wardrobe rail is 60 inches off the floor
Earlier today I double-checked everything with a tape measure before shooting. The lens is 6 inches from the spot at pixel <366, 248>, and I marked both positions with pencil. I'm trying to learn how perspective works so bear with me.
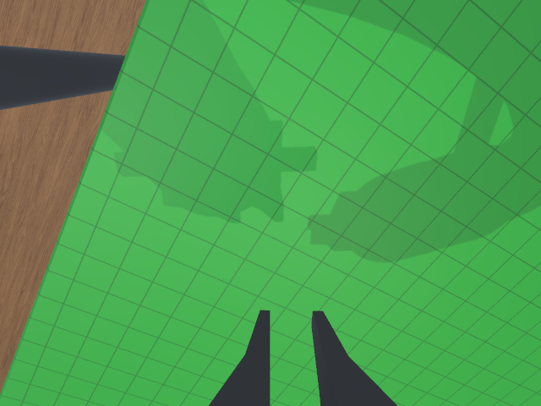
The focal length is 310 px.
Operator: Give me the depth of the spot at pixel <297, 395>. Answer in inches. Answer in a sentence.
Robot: The depth of the spot at pixel <297, 395> is 8 inches.
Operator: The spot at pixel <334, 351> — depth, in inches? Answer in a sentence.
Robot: The spot at pixel <334, 351> sits 3 inches from the camera.
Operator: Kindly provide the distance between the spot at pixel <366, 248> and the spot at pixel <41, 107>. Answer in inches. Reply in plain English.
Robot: Straight-line distance, the spot at pixel <366, 248> to the spot at pixel <41, 107>: 39 inches.
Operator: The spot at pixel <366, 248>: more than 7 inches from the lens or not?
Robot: no
